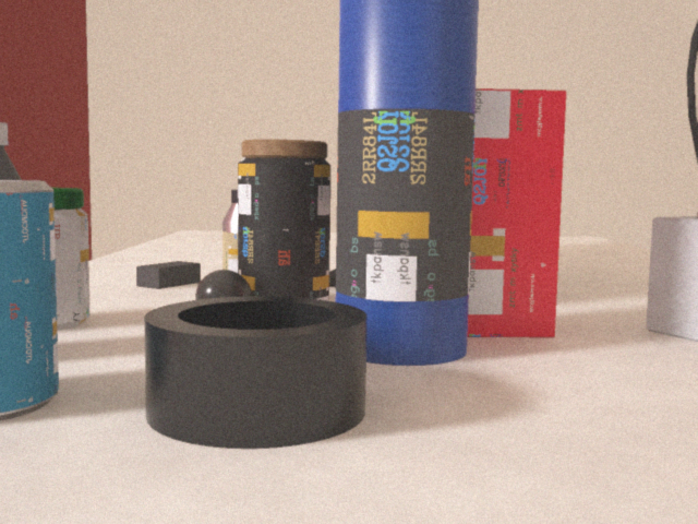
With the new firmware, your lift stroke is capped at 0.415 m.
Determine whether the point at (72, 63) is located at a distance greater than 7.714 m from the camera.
No
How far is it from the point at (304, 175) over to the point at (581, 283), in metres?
0.383
